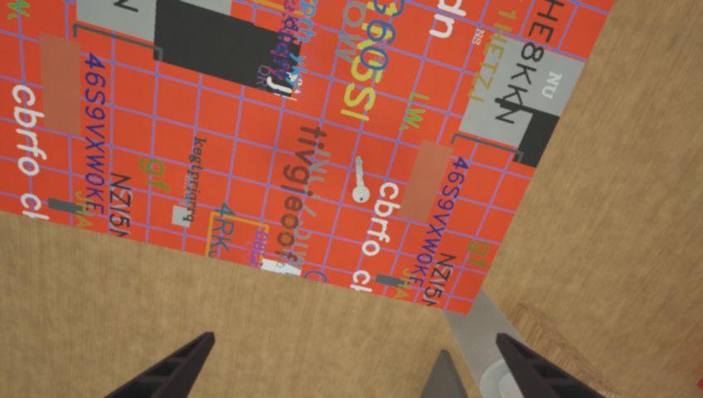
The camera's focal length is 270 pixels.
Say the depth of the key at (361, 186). 29.3 centimeters.
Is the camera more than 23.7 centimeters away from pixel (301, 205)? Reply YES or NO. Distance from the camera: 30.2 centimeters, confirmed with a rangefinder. YES.
